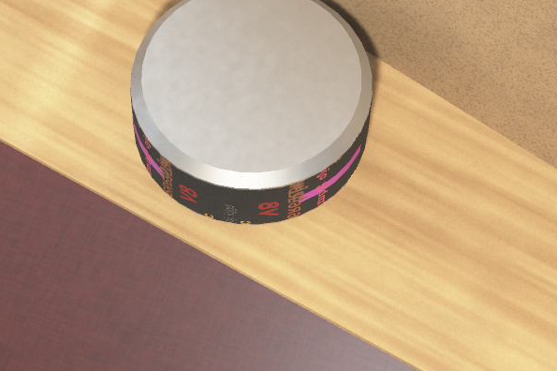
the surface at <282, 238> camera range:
701 mm
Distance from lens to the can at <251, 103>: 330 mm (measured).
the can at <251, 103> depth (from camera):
330 mm
